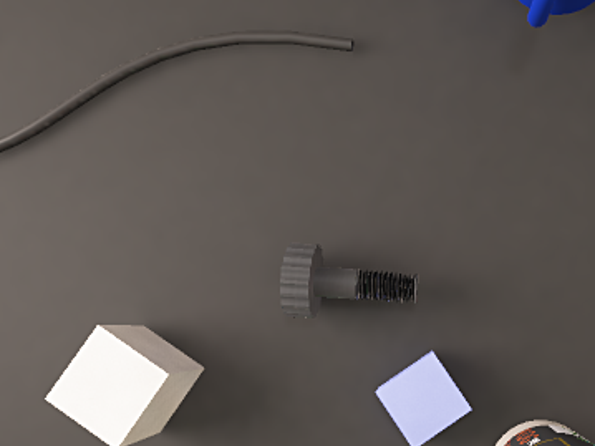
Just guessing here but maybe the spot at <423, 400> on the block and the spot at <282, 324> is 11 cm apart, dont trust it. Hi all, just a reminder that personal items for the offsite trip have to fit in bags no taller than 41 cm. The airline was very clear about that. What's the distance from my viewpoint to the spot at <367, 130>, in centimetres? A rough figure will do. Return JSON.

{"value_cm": 31}

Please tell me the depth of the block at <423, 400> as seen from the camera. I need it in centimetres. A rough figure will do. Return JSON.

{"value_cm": 25}

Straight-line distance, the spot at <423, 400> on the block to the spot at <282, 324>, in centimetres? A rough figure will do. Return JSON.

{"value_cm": 9}

